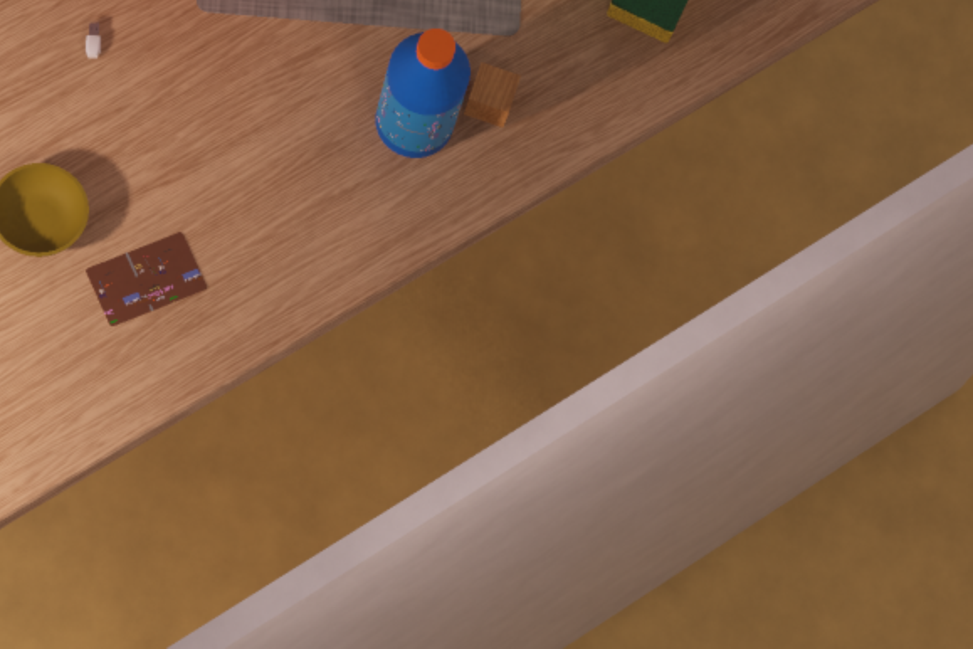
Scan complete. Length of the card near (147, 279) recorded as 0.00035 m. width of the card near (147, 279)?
Around 0.05 m
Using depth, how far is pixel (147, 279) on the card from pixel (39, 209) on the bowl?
Around 0.11 m
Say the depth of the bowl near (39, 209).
Around 2.61 m
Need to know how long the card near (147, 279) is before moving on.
About 0.08 m, going by the photo. Is 0.00035 m a typo?
